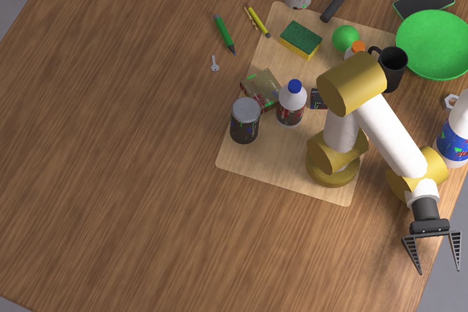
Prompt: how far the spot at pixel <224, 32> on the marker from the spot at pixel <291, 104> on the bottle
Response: 30 cm.

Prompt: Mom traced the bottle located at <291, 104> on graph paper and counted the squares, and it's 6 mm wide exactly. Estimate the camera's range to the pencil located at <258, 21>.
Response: 223 cm.

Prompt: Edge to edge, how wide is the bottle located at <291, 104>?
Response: That 6 mm doesn't fit this picture. I'd estimate 6 cm.

